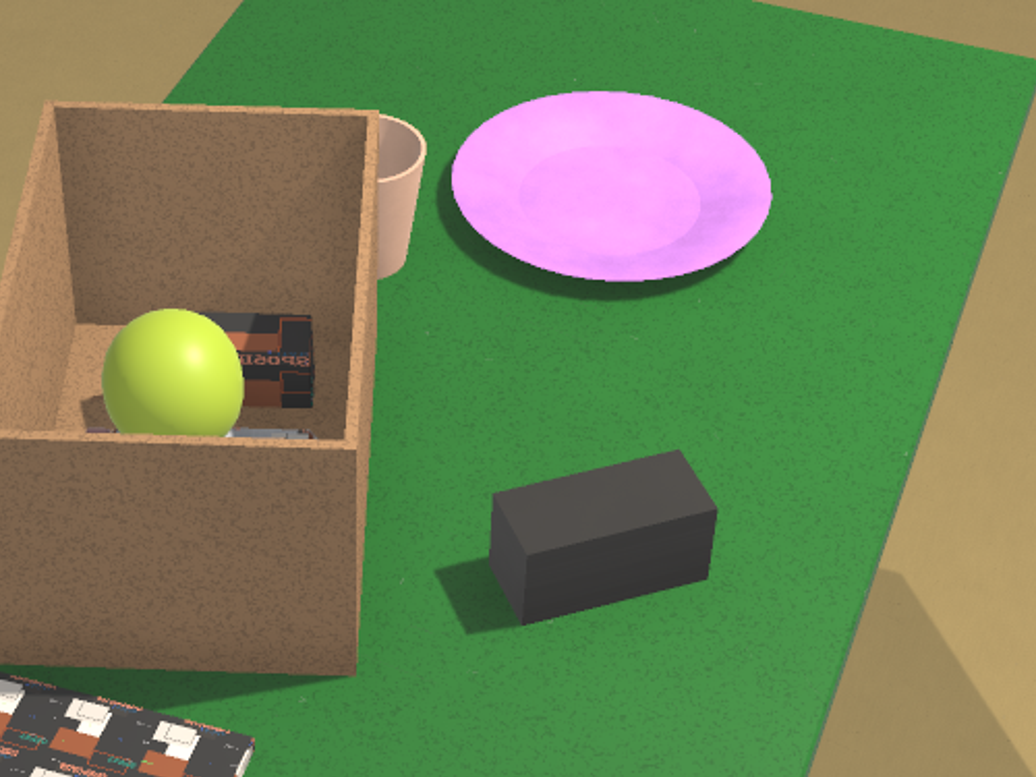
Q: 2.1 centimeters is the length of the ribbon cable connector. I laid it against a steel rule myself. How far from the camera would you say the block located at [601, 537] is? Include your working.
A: True span: about 13.3 cm
Edge pixels: (489, 564), (716, 507)
Span in the image = sqrt((716 - 489)^2 + (564 - 507)^2) = 234 px
Focal length: about 2400 px
Distance from the camera = focal length * true span / span in the image = 2400 * 13.3 / 234 = 136.4 cm
